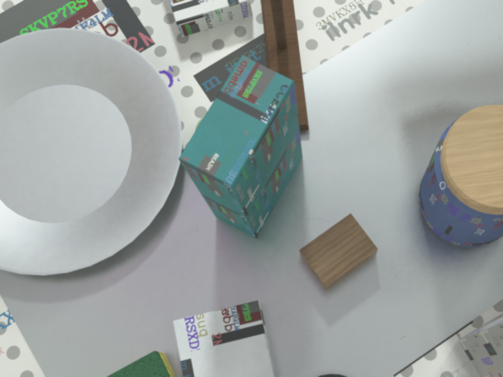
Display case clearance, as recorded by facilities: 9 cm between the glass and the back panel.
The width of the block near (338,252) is 5 cm.
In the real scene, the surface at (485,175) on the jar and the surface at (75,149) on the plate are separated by 36 cm, point to point.
